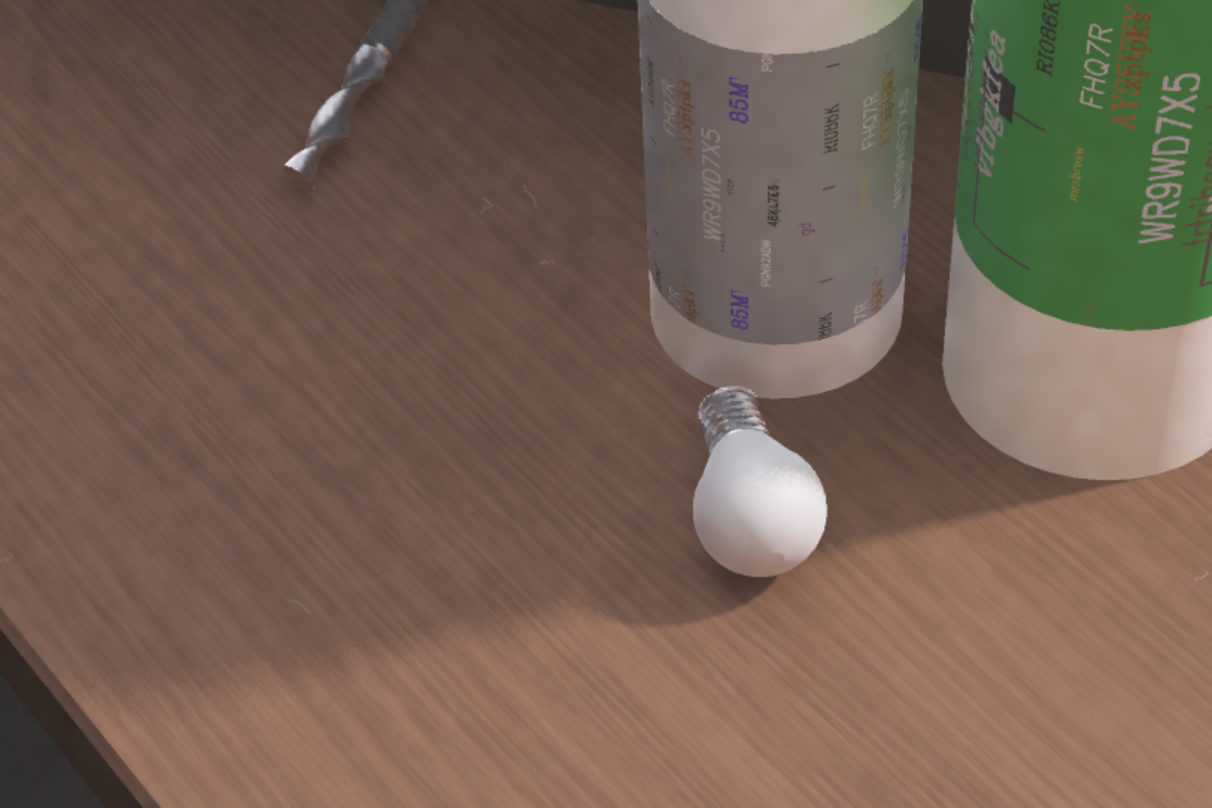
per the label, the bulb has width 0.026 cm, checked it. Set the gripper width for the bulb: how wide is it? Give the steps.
0.026 cm can't be right, so I'll go by the picture.
Distance ≈ 45.5 cm
Edges: (701, 478), (821, 486)
Size in the image = √((821 − 701)² + (486 − 478)²) = 120 px
Focal length ≈ 2530 px
Real size = distance × size in the image / focal length = 45.5 × 120 / 2530 = 2.2 cm
